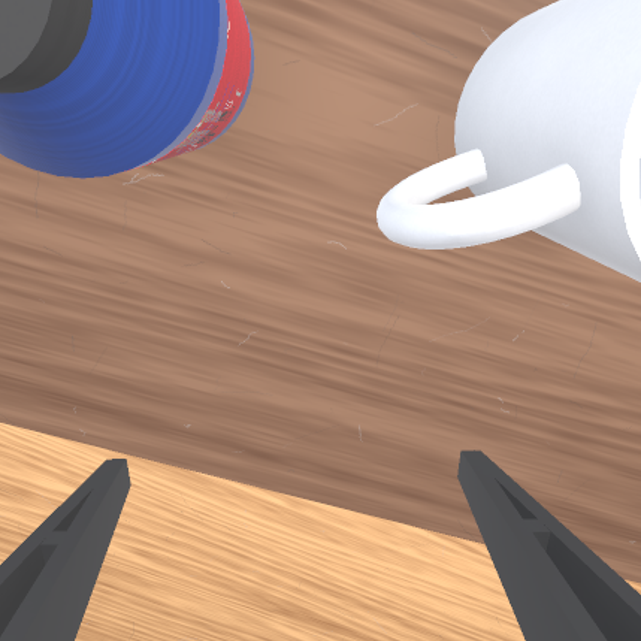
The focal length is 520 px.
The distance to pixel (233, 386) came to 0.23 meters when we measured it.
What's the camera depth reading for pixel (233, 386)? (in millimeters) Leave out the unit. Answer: 230
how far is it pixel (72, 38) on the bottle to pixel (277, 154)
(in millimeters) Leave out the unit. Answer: 123
